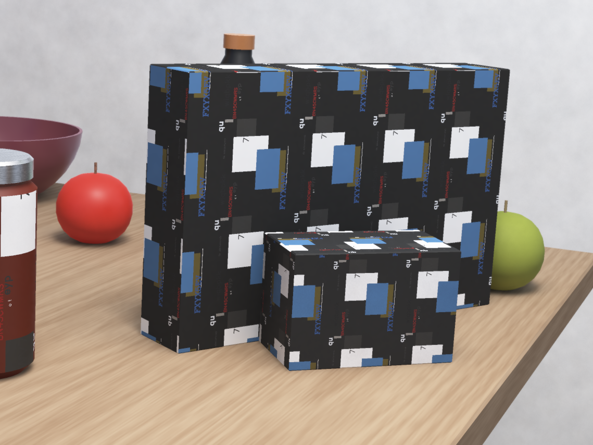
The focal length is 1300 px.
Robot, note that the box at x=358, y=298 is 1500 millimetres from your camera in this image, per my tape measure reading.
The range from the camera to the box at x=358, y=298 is 1500 millimetres.
